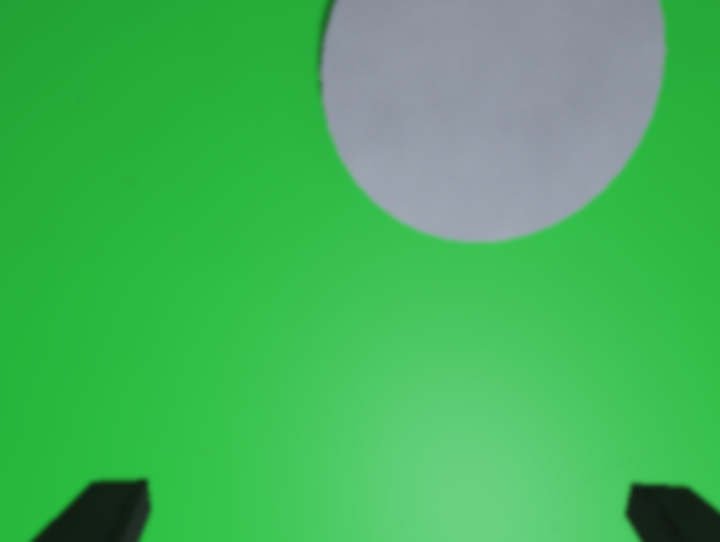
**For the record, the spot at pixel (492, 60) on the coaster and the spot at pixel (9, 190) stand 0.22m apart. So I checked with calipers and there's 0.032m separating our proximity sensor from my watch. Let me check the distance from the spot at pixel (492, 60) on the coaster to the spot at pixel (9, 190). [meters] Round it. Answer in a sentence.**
It comes to 0.22m.

